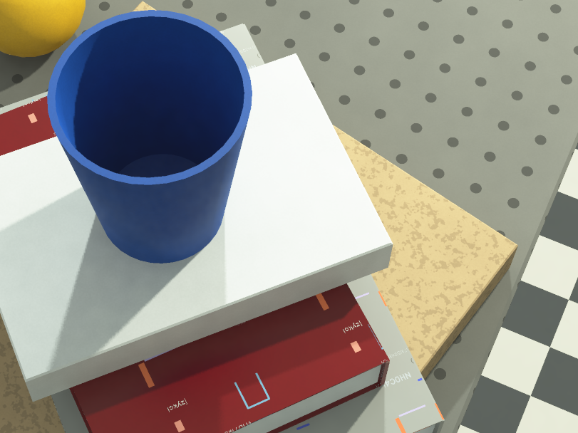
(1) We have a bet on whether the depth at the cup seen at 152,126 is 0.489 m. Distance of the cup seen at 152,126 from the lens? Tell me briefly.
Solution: Looks like 0.617 m.
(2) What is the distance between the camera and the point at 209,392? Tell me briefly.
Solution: Roughly 0.615 m.
